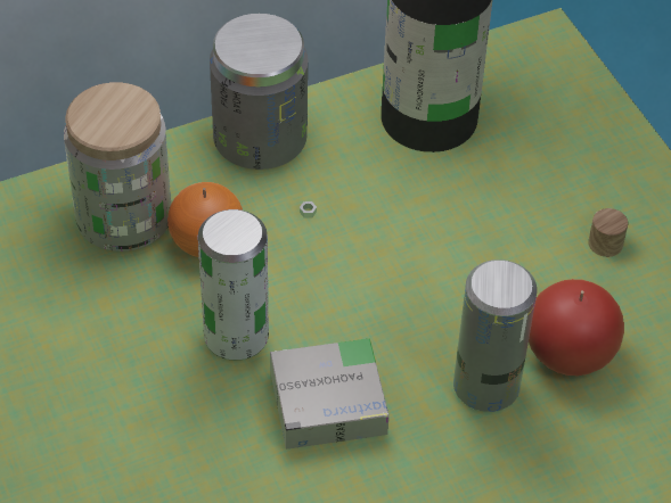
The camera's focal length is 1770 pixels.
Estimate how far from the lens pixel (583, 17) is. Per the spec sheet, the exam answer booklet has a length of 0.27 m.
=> approximately 2.92 m
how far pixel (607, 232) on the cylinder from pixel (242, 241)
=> approximately 0.33 m
